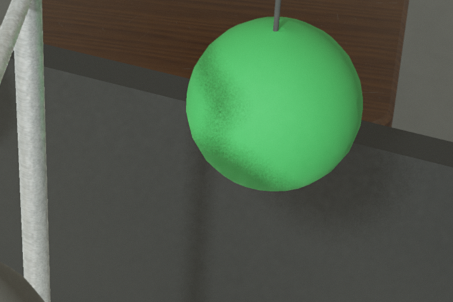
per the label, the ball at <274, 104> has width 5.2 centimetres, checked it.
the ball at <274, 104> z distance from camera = 39.9 centimetres.
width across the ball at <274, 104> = 5.2 centimetres.
